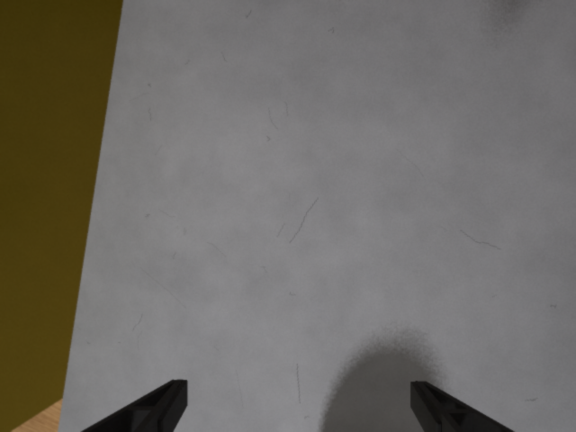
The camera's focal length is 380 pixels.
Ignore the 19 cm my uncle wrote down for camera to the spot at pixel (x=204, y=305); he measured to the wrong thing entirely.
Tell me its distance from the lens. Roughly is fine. 26 cm
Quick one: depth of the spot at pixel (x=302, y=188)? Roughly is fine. 23 cm
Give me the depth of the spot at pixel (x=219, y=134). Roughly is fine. 24 cm
